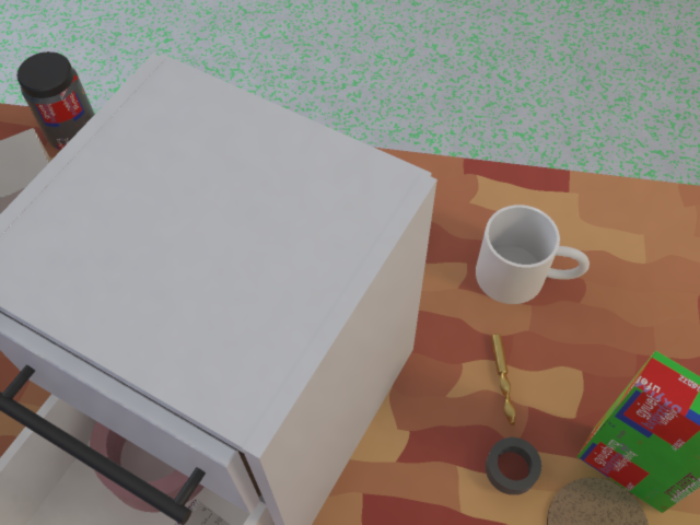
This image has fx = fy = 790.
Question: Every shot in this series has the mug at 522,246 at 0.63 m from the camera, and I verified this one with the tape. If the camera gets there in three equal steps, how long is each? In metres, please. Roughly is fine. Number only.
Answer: 0.21

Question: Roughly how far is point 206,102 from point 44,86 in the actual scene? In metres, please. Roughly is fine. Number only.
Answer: 0.25

